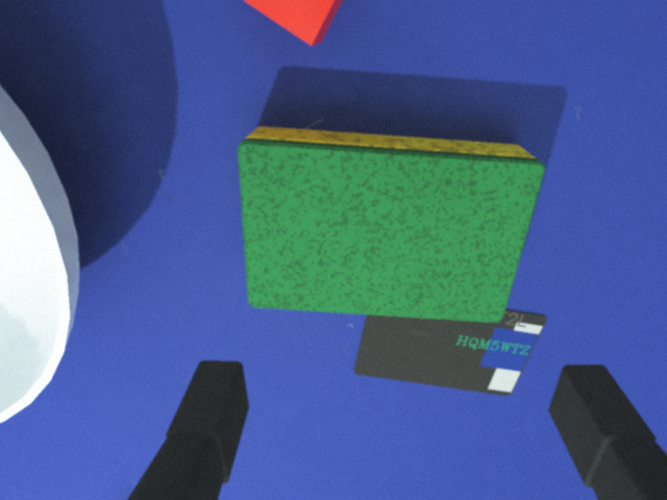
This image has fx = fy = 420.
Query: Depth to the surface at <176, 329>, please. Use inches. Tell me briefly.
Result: Measured from the camera, the surface at <176, 329> is 8.4 inches away.
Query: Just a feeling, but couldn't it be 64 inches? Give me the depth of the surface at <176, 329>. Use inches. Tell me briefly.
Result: Seen from the camera, the surface at <176, 329> lies at a depth of 8.4 inches.
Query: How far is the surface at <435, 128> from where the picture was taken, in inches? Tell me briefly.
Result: The surface at <435, 128> sits 6.3 inches from the camera.
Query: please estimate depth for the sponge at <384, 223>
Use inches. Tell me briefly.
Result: The camera is separated from the sponge at <384, 223> by 5.9 inches.
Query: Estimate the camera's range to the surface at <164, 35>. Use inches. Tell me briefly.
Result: The surface at <164, 35> sits 6 inches from the camera.
